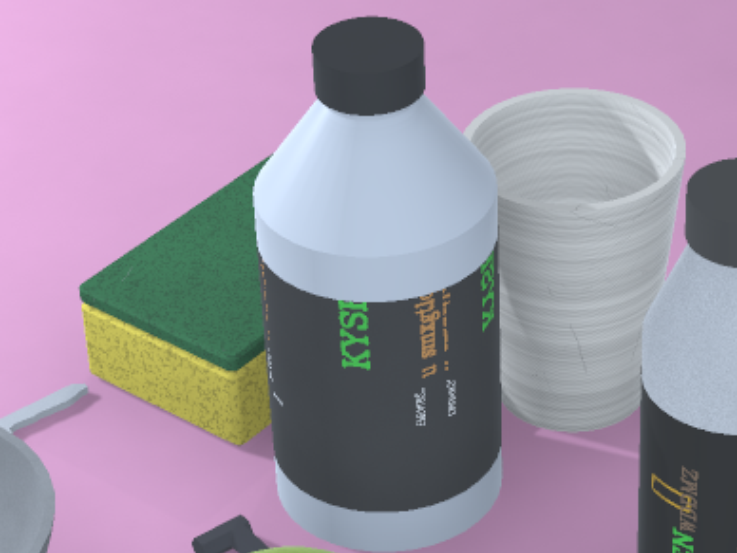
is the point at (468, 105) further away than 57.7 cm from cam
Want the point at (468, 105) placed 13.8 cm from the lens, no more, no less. Yes.
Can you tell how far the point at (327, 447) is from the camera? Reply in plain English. The distance between the lens and the point at (327, 447) is 73.7 cm.
